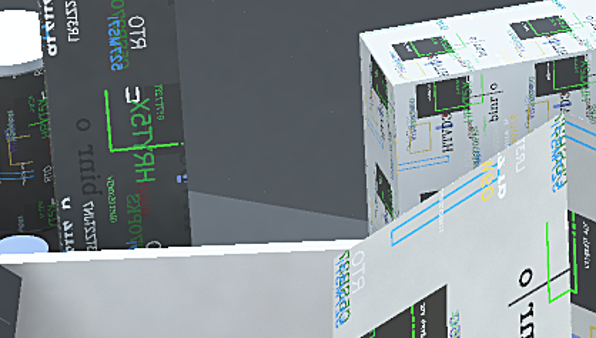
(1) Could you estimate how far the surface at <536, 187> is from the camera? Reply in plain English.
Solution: It's about 6.1 ft away.
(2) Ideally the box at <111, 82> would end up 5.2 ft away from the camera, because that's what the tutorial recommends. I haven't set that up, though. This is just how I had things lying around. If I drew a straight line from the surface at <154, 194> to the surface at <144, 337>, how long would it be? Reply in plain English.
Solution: Just about 0.4 ft.
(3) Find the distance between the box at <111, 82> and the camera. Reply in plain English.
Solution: About 7.3 ft.
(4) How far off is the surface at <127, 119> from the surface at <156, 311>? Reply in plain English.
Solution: 0.5 ft
